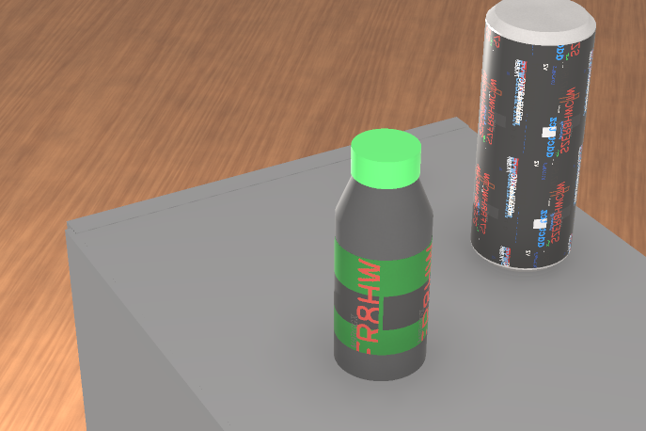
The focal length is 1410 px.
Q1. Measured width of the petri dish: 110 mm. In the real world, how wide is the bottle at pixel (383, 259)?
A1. 42 mm

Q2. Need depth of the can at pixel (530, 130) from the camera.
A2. 678 mm

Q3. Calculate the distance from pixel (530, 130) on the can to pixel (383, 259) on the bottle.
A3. 114 mm

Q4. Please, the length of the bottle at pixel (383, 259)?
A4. 116 mm

